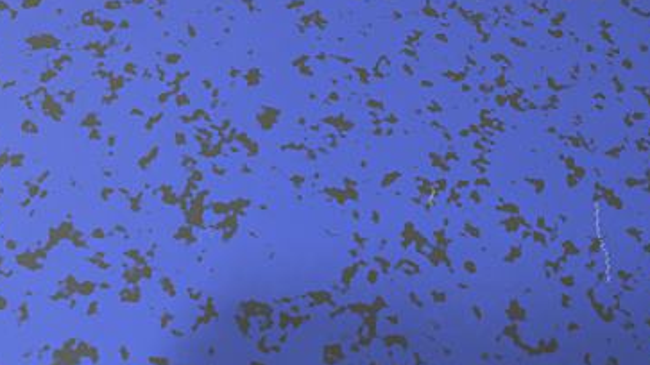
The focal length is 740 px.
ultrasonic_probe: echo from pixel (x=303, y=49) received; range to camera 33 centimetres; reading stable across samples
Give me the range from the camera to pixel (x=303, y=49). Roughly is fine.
33 centimetres

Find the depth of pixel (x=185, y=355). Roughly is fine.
25 centimetres

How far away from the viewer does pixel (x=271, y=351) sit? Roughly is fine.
26 centimetres

